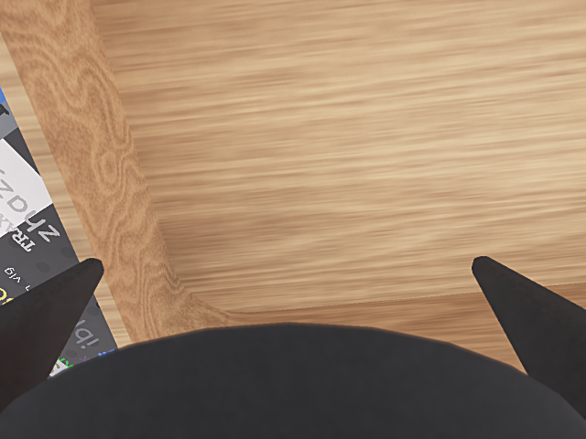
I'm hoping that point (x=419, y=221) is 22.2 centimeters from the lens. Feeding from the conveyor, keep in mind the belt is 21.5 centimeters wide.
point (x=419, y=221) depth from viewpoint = 16.2 centimeters.
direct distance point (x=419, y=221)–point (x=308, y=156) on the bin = 5.9 centimeters.
